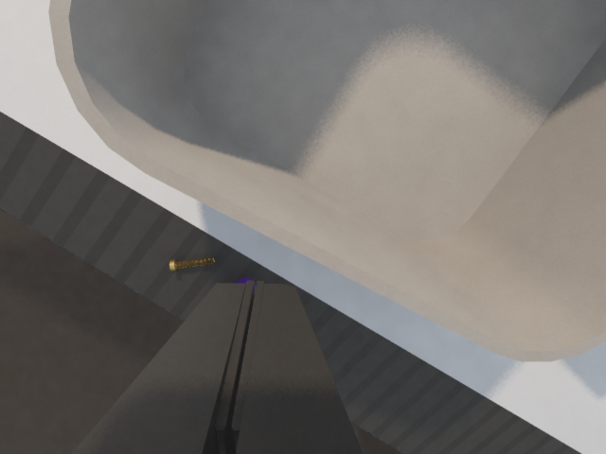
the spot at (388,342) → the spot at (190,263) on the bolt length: 102 mm
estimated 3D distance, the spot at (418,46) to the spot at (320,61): 36 mm
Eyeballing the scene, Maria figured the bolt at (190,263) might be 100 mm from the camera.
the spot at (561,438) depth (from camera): 205 mm
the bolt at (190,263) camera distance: 151 mm
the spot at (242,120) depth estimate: 134 mm
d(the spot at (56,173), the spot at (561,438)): 290 mm
